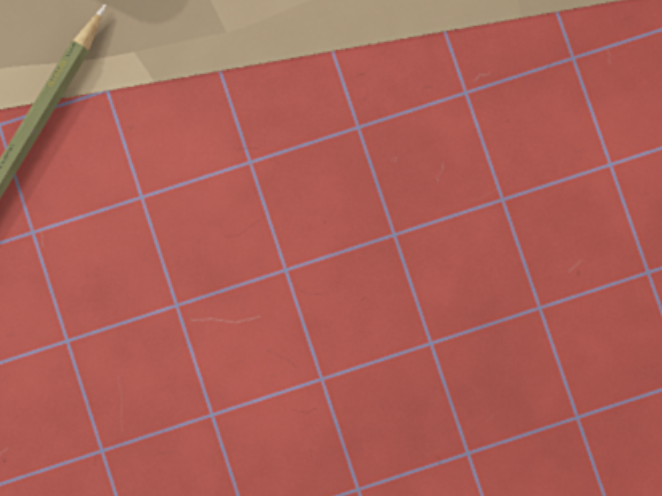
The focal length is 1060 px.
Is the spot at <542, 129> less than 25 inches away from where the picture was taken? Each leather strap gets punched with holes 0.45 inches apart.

Yep.

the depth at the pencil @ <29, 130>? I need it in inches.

17

